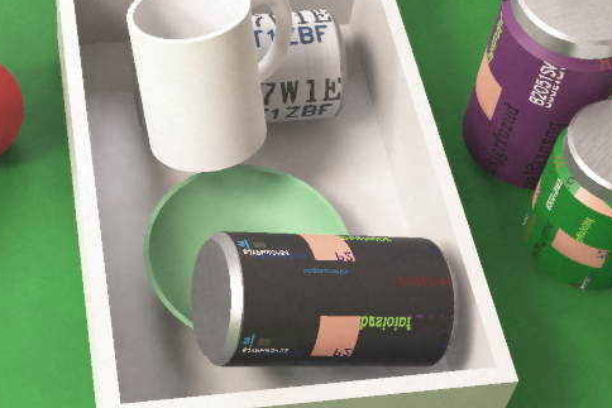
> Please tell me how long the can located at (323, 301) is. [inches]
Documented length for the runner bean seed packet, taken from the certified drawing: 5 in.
Approximately 5.2 in.
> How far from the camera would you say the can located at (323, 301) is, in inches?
Approximately 26 in.
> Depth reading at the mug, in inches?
Approximately 28 in.
